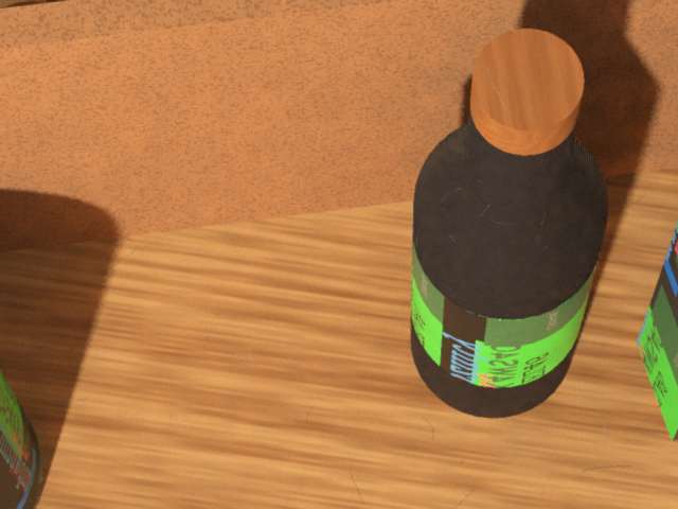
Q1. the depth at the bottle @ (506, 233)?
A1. ~64.8 centimeters

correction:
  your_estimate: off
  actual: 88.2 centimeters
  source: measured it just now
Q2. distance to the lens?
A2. 88.2 centimeters

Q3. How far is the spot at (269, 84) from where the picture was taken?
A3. ~97.3 centimeters

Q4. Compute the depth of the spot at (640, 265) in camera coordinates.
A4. ~111.4 centimeters

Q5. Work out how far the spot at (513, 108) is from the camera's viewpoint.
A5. ~80.3 centimeters

